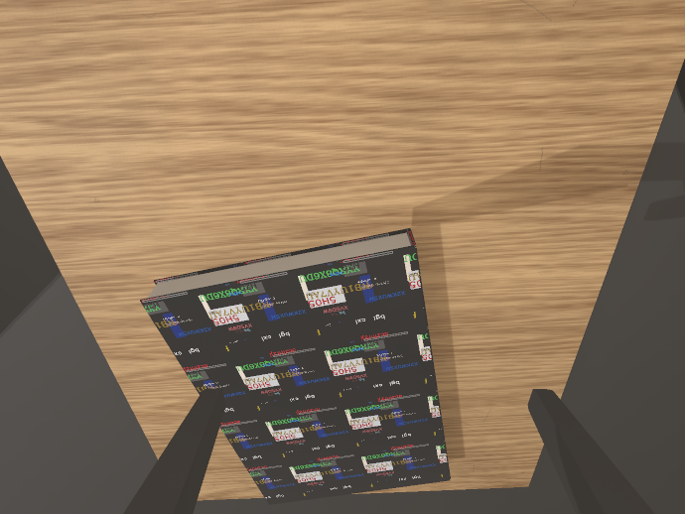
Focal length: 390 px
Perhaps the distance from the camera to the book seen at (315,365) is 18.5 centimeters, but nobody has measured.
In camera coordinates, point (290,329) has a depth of 23.1 centimeters.
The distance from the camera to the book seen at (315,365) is 24.7 centimeters.
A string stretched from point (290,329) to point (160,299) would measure 7.5 centimeters.
